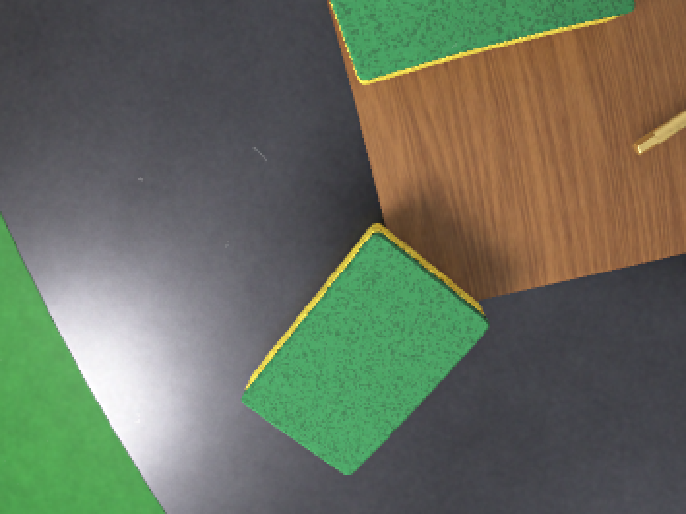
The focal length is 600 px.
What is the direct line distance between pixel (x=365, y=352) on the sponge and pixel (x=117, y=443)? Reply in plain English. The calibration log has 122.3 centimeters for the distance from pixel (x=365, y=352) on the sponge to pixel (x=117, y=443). It comes to 122.3 centimeters.
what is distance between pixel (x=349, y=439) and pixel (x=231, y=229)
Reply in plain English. I get 10.1 centimeters.
